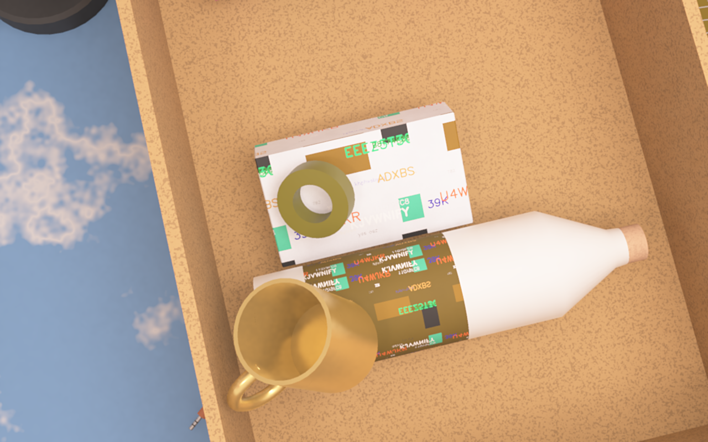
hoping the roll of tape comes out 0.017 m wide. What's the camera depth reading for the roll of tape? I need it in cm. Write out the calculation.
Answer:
Real size ≈ 5.7 cm
Edge pixels: (287, 175), (344, 222)
Size in the image = √((344 − 287)² + (222 − 175)²) = 74 px
Focal length ≈ 980 px
Distance = focal length × real size / size in the image = 980 × 5.7 / 74 = 75.5 cm
